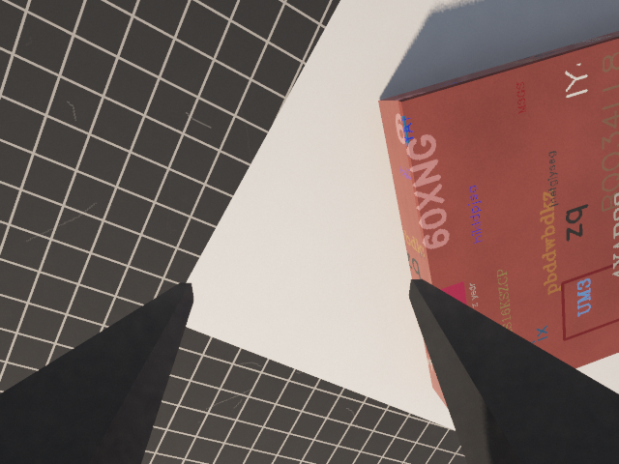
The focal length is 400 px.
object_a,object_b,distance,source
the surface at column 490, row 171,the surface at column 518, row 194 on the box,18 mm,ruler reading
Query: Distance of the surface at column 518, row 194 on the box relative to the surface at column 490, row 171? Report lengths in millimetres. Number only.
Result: 18
